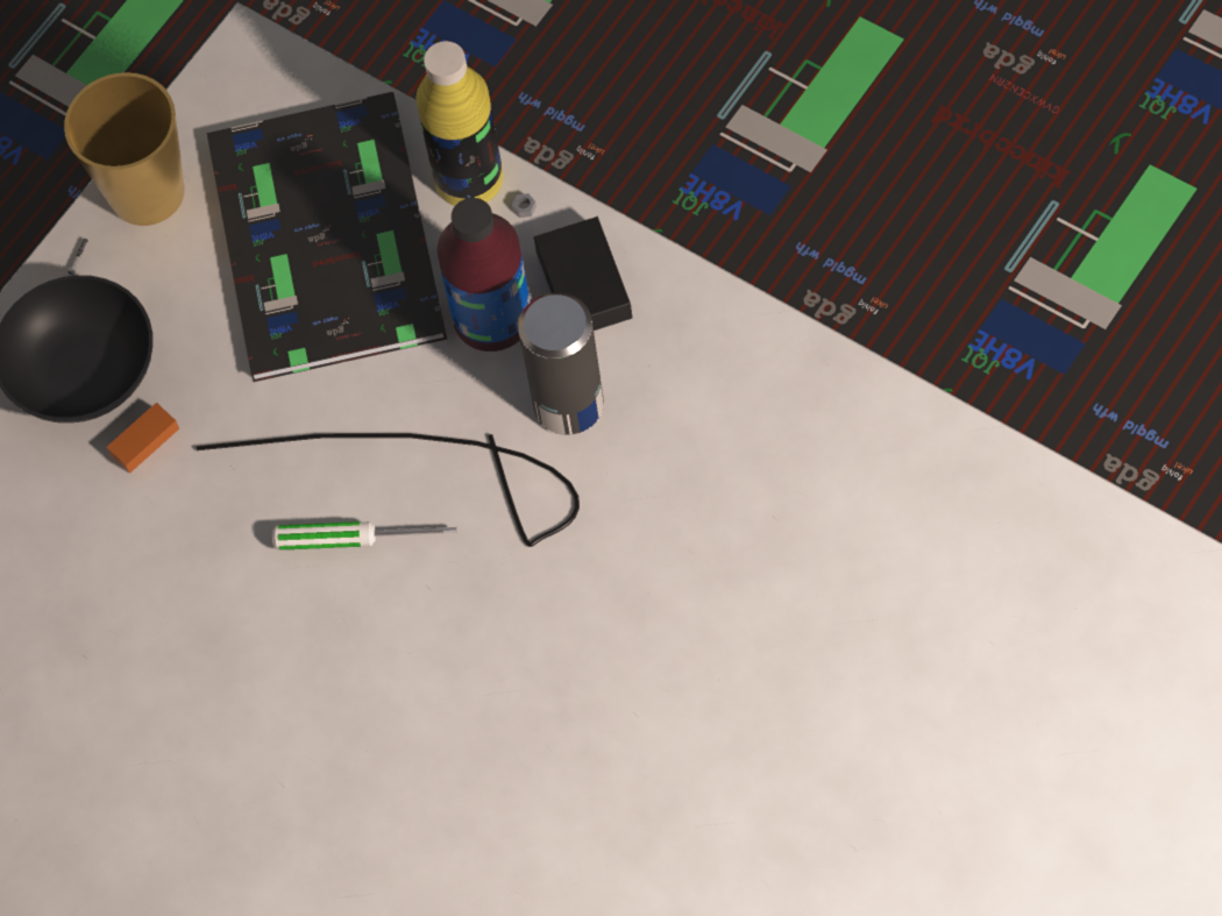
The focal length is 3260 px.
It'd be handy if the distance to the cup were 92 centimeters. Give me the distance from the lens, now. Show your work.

Actual size ≈ 11.8 cm
Opposite edges: (93, 82), (178, 206)
Apparent size = √((178 − 93)² + (206 − 82)²) = 150 px
Distance = focal length × actual size ÷ apparent size = 3260 × 11.8 ÷ 150 = 256.5 cm
